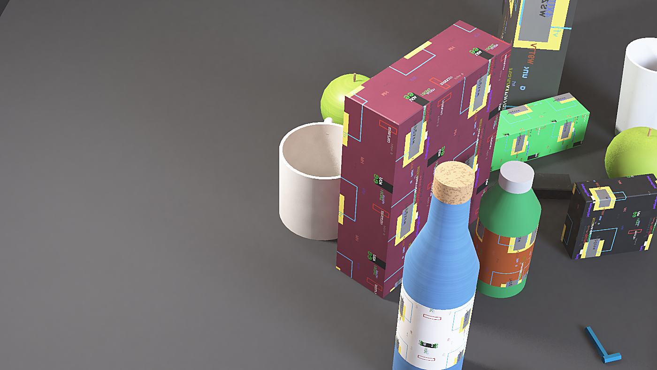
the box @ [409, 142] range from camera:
90 centimeters.
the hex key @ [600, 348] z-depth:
97 centimeters.
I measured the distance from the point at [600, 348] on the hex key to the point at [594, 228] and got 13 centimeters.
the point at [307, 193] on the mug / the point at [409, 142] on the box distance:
17 centimeters.
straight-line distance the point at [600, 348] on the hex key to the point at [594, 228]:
13 centimeters.
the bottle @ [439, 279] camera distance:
86 centimeters.
